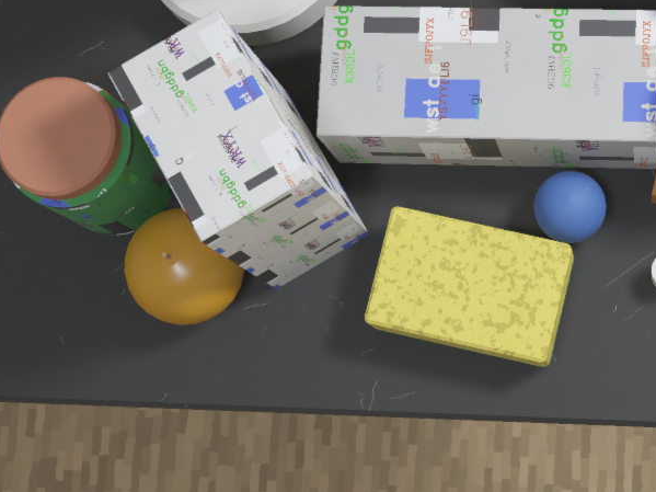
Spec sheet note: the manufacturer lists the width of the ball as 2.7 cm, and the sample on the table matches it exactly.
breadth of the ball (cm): 2.7
